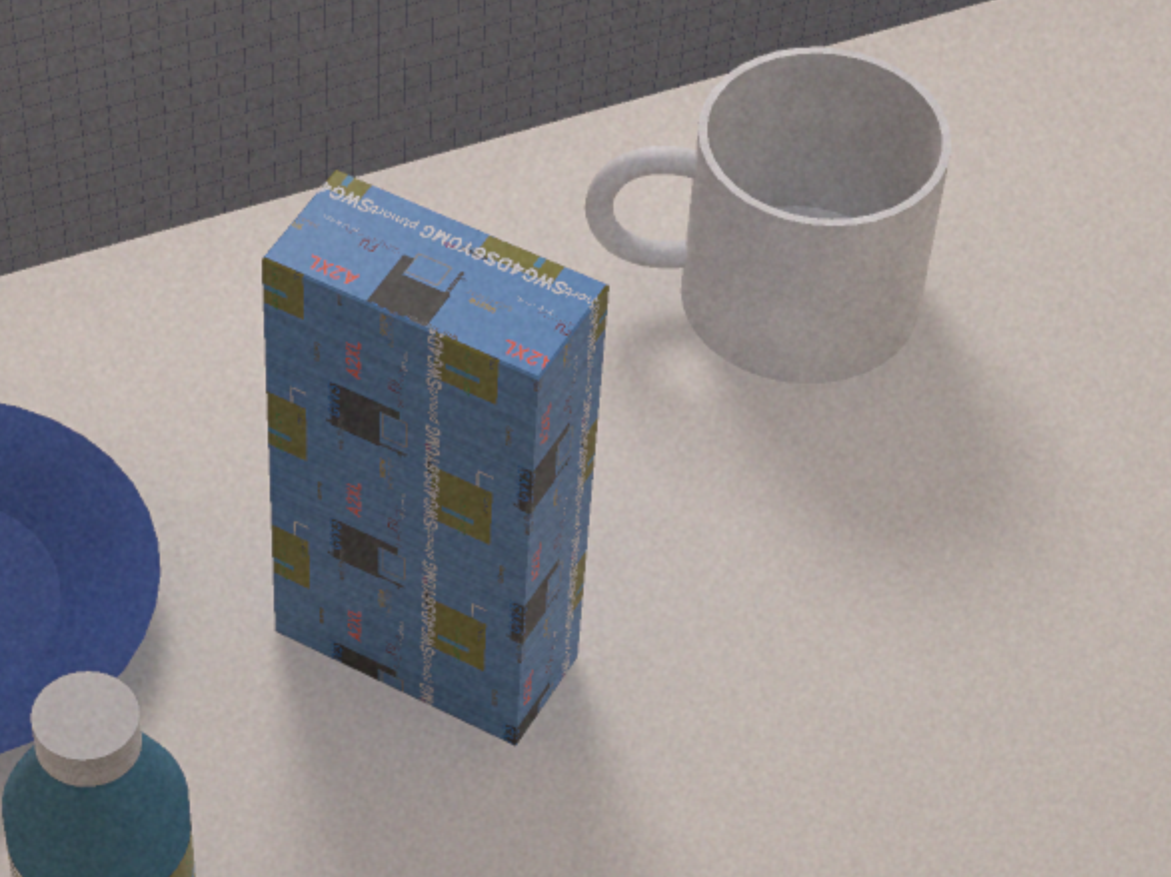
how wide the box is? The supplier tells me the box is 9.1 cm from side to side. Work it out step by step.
Actual size = 9.1 cm (your figure)
Answer: 9.1 cm
